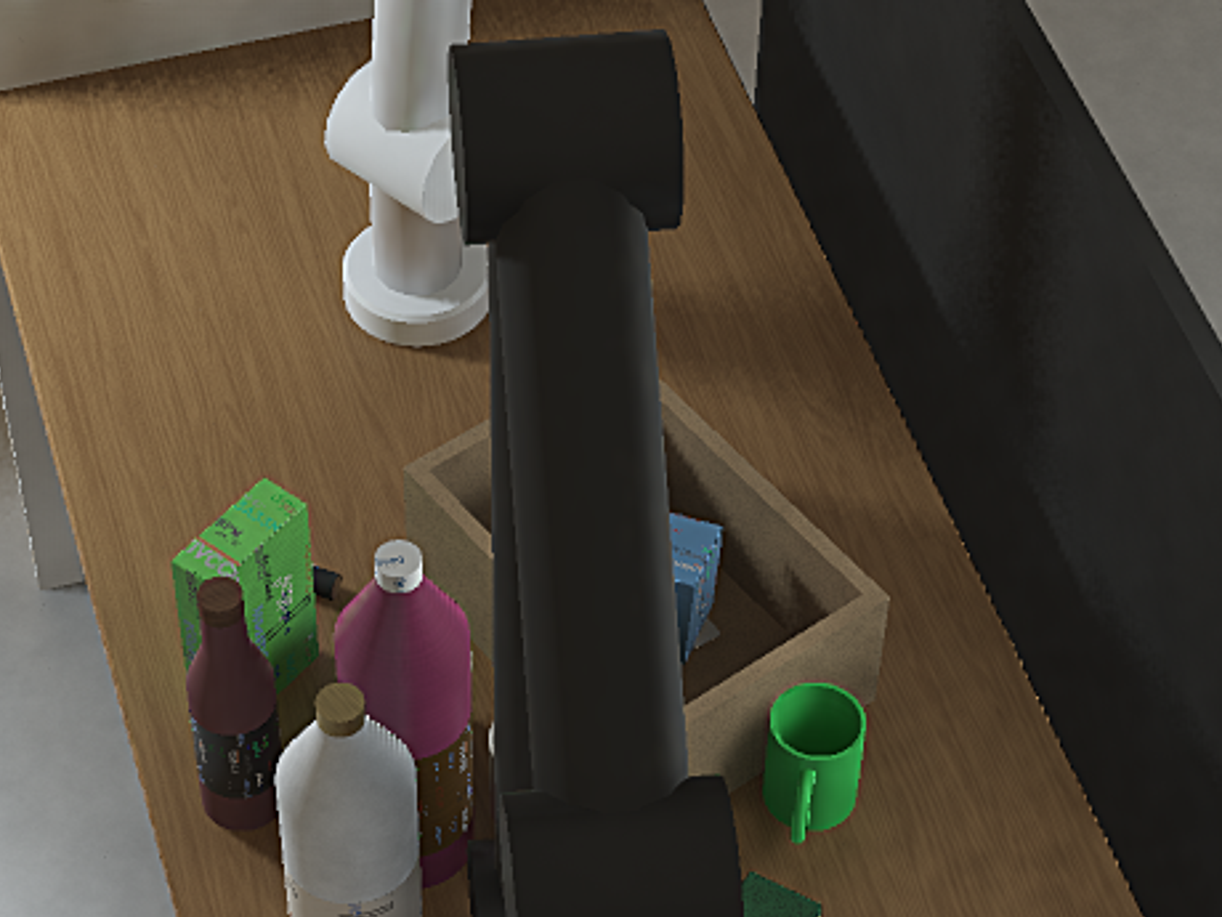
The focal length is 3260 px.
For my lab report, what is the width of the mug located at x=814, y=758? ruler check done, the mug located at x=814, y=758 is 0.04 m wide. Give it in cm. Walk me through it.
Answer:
True span ≈ 4.0 cm (as stated)
There's nothing to calculate: the width is 4.0 cm.
